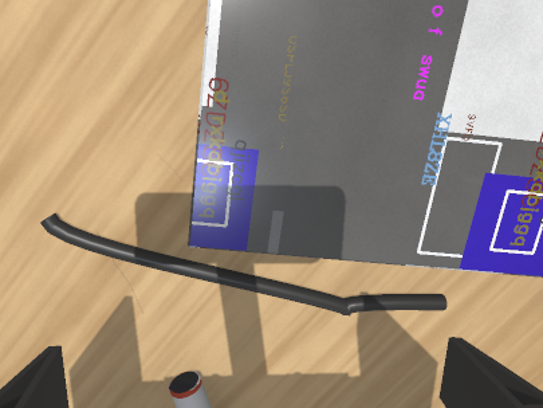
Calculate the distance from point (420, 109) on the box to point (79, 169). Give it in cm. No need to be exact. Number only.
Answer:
12
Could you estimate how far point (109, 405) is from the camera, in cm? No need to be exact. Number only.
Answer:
19
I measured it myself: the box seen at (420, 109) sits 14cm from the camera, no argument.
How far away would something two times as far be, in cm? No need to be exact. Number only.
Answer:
28
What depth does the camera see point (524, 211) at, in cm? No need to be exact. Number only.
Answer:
15
